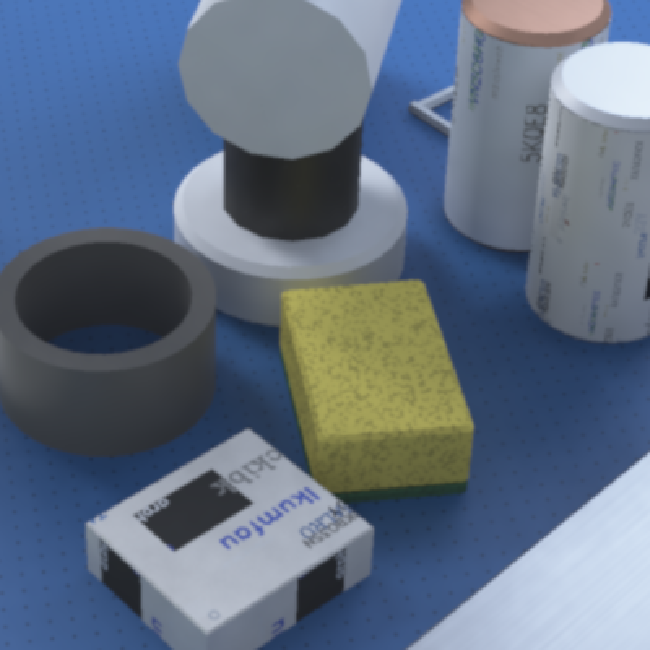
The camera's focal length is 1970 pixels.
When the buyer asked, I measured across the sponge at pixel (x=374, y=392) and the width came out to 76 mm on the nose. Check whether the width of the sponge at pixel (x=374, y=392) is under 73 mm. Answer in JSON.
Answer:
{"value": false}
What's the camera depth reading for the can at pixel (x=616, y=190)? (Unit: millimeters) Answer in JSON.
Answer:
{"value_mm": 906}
